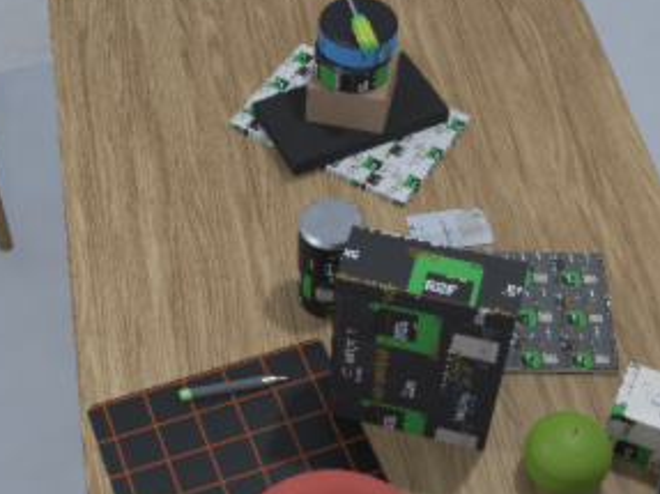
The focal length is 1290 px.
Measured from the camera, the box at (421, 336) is 112.4 centimetres away.
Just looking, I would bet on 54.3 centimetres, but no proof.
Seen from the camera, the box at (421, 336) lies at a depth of 112.4 centimetres.
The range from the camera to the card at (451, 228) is 141.5 centimetres.
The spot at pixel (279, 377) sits 127.7 centimetres from the camera.
